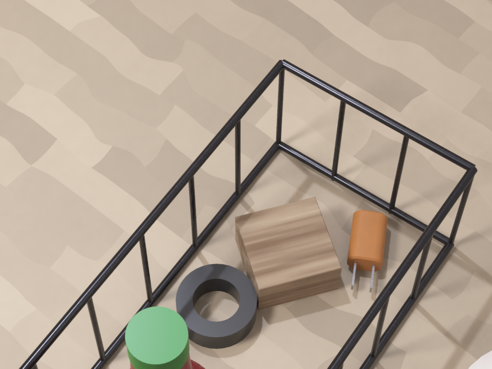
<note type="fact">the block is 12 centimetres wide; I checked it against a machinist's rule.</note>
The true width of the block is 12 centimetres.
